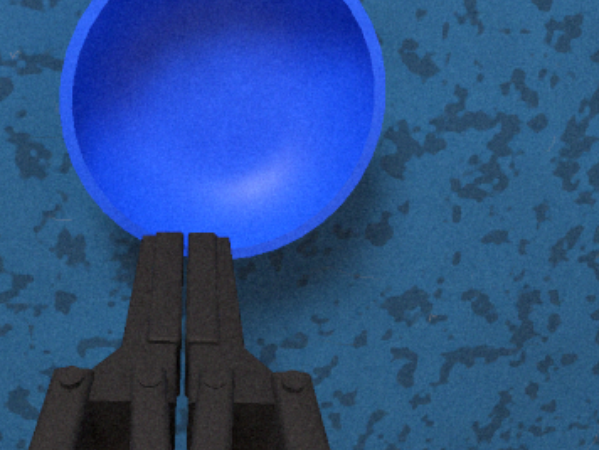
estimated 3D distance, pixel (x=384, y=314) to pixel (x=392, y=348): 1.3 cm.
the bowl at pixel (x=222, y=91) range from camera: 19.3 cm.
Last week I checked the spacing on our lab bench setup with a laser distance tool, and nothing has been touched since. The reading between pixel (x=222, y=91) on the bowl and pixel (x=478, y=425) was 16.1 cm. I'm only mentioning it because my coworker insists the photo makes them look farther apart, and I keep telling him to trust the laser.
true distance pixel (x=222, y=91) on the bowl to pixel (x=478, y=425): 16.1 cm.
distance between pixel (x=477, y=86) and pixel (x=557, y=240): 6.5 cm.
